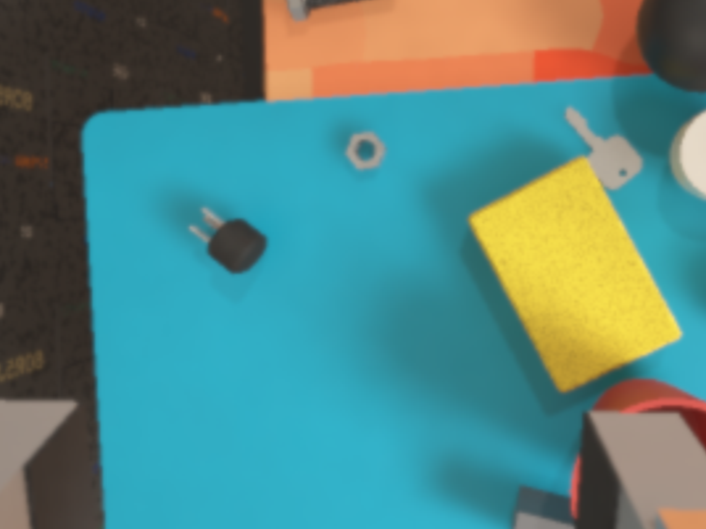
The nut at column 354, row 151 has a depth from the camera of 45.7cm.
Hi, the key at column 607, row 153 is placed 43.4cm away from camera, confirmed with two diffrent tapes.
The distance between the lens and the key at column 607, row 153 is 43.4cm.
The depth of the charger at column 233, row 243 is 45.1cm.
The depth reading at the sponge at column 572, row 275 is 41.8cm.
